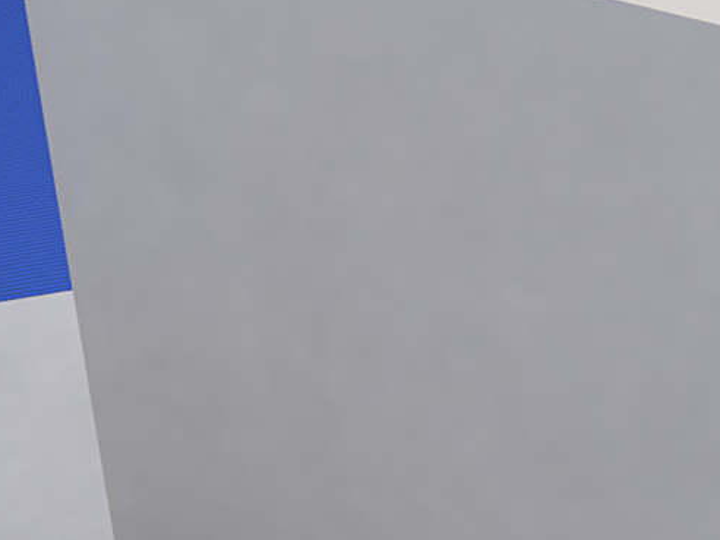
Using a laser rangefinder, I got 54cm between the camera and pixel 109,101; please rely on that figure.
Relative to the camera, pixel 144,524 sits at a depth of 65cm.
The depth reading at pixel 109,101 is 54cm.
